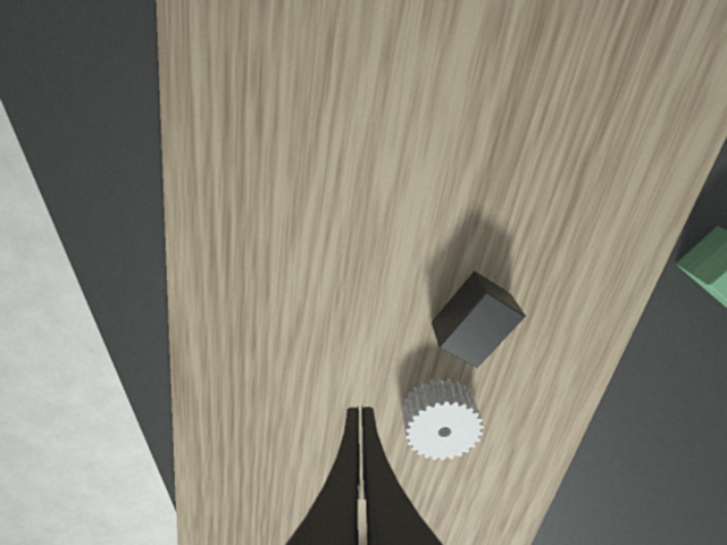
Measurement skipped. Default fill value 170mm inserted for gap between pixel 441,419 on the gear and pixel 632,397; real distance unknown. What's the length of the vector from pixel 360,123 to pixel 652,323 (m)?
Around 0.21 m, point to point.
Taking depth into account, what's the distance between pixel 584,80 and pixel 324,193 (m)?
0.132 m
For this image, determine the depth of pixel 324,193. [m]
About 0.233 m.
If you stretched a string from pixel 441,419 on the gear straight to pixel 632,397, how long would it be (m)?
My estimate is 0.133 m.
